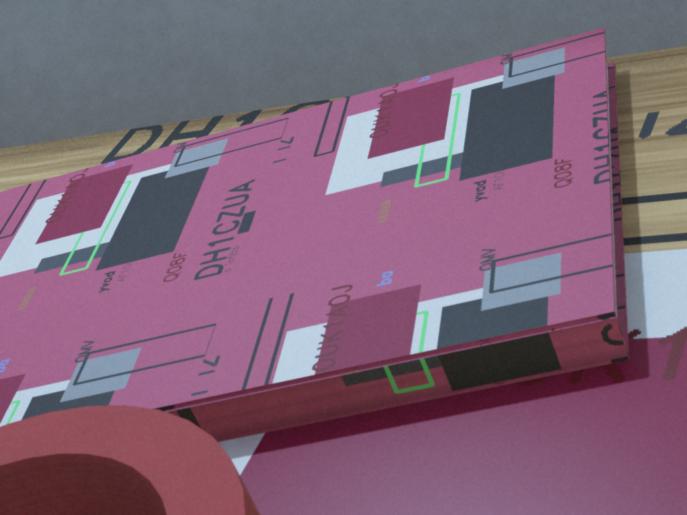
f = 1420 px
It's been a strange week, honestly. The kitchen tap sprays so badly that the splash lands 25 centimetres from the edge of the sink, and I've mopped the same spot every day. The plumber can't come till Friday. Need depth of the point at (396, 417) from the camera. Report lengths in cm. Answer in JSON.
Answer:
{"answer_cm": 31.6}
